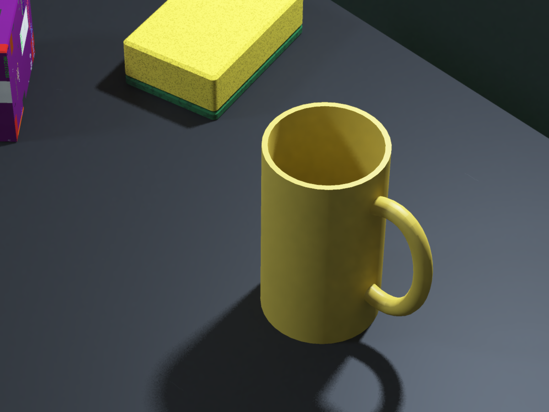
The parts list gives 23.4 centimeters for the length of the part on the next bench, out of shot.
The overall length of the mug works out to 12.9 centimeters.
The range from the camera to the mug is 92.2 centimeters.
